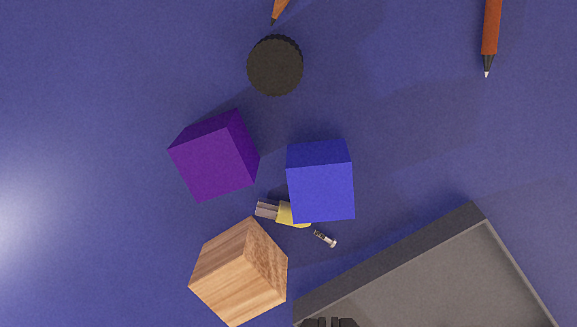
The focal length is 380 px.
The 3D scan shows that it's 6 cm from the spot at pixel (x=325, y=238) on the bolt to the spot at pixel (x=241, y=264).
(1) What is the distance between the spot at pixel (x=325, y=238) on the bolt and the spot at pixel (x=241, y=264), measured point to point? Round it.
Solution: 6 cm.
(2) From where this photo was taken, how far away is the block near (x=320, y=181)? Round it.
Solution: Approx. 19 cm.
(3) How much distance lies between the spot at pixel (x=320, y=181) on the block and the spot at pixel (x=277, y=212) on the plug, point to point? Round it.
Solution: Approx. 5 cm.
